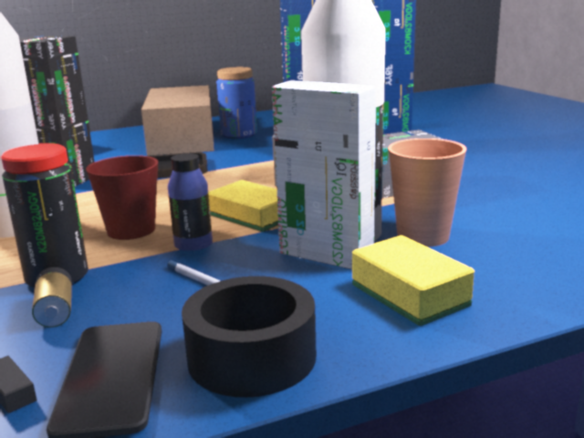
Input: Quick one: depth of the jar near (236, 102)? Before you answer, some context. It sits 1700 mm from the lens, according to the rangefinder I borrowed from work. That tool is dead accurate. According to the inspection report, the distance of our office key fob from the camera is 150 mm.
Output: From what you told me, 1700 mm.
